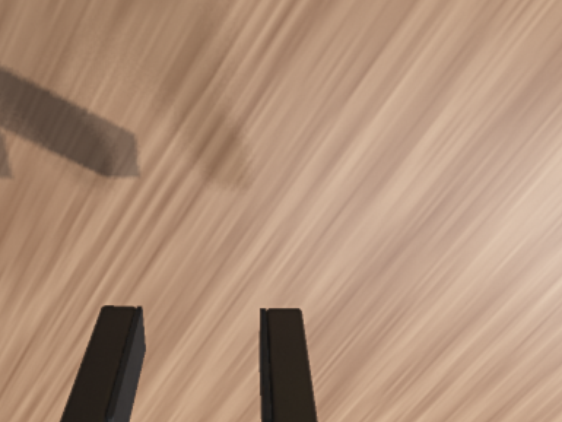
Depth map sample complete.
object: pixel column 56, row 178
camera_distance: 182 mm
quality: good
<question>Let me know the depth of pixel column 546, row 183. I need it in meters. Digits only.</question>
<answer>0.196</answer>
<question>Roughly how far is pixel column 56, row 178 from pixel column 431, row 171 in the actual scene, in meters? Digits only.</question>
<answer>0.124</answer>
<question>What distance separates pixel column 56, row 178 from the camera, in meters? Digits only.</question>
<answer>0.182</answer>
